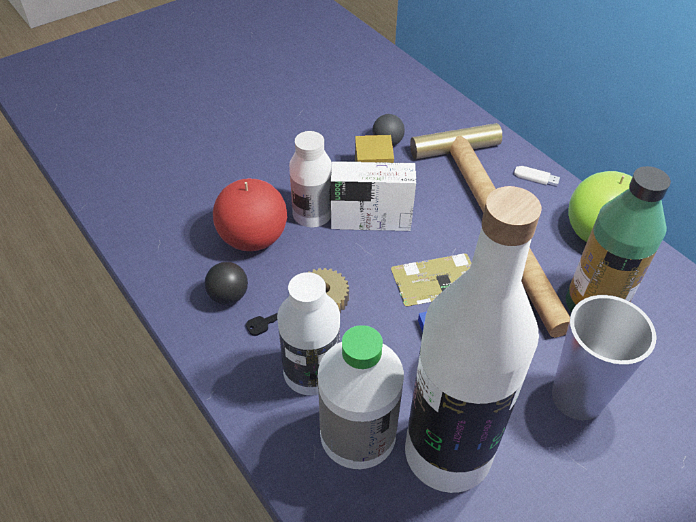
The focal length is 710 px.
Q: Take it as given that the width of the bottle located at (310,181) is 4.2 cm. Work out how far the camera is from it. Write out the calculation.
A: Real span ~ 4.2 cm (your figure)
Edges: (290, 179), (330, 179)
Apparent span = 330 - 290 = 40 px
Depth = focal length * real span / apparent span = 710 * 4.2 / 40 = 74.5 cm
